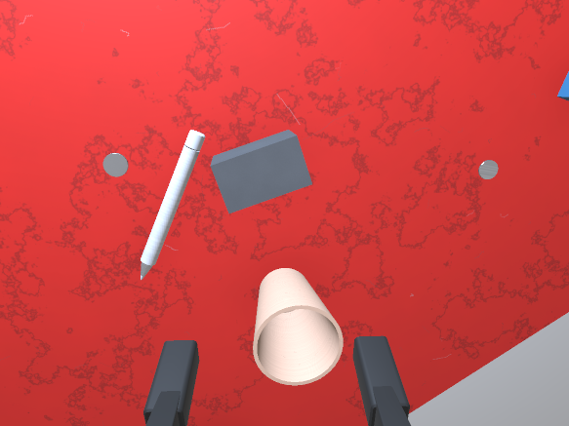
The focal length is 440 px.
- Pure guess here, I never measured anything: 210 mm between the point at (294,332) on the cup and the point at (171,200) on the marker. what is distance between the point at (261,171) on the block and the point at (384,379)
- 230 mm
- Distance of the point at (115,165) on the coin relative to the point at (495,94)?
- 334 mm
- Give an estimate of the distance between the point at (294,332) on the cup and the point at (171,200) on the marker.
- 158 mm
